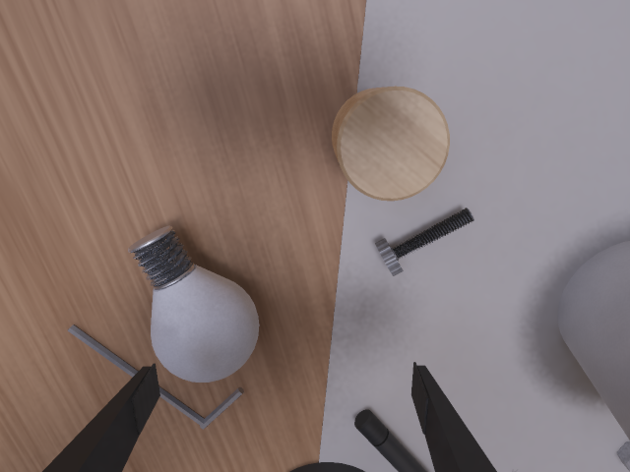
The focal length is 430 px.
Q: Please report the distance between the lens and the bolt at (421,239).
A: 0.157 metres.
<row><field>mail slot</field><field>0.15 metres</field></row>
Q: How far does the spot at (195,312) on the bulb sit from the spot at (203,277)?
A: 0.013 metres.
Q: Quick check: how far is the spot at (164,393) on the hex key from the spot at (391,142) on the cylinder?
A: 0.147 metres.
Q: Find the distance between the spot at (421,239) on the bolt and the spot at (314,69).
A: 0.072 metres.
